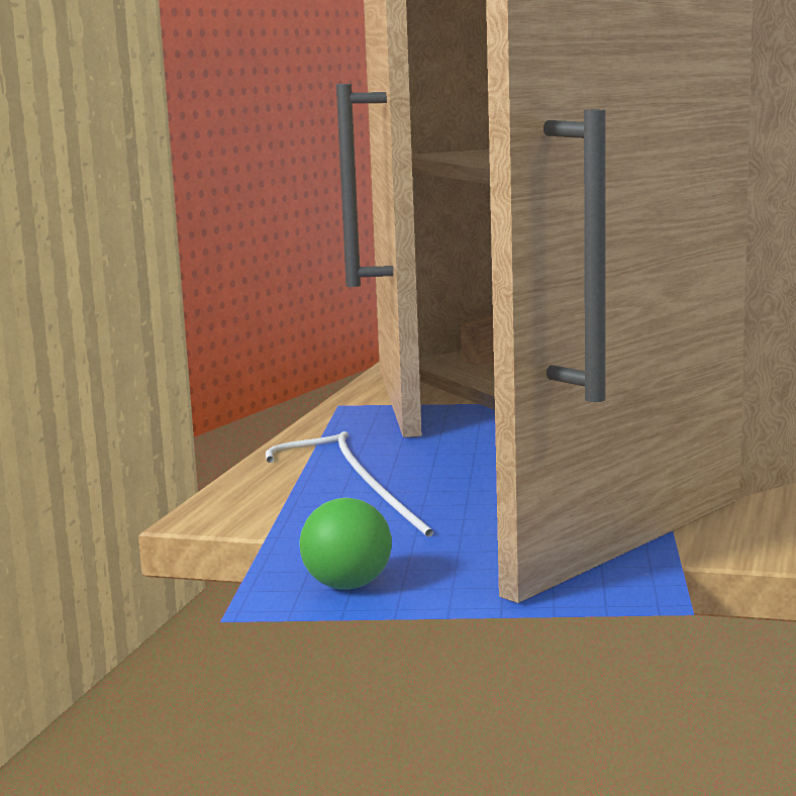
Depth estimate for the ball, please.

That's 746 millimetres.

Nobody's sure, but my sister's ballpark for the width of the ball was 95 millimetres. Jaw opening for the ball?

That'd be about 49 millimetres.

